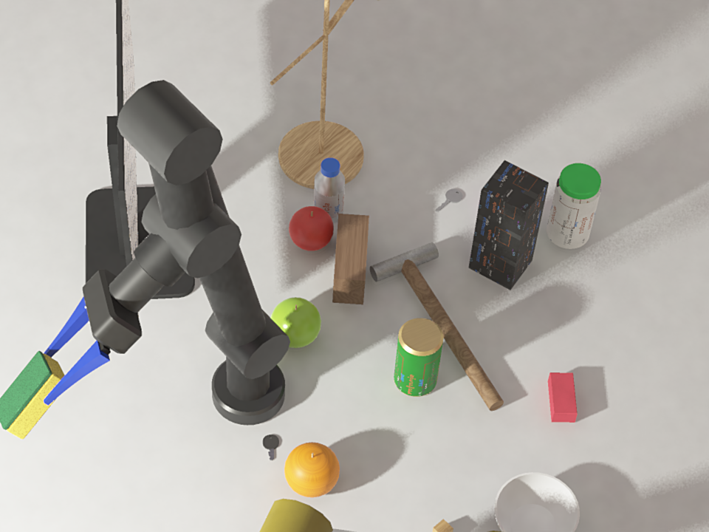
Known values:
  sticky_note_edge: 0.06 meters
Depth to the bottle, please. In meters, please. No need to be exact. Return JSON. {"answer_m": 2.7}
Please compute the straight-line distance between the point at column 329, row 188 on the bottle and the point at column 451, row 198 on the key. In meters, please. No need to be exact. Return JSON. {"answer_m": 0.2}
